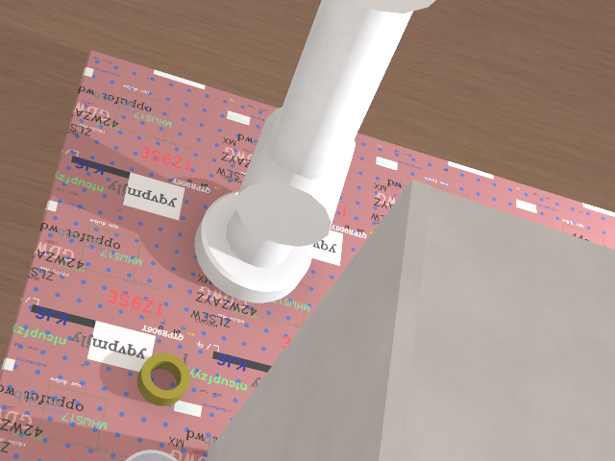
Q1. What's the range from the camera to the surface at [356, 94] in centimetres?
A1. 106.6

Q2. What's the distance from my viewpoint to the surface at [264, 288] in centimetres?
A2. 129.6

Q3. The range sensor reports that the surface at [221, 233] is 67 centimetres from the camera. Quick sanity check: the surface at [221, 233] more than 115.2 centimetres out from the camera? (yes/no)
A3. no

